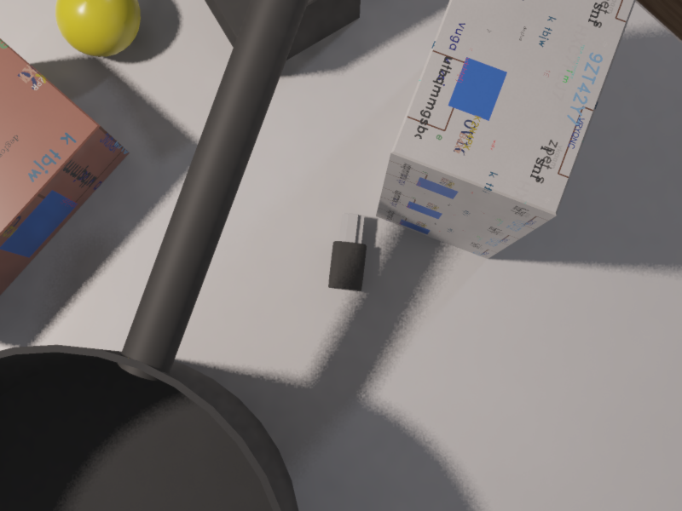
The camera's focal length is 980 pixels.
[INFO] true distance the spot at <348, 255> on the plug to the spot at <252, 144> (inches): 5
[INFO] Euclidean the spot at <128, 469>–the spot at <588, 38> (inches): 12
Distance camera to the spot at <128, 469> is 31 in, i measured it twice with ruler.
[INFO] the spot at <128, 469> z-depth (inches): 31
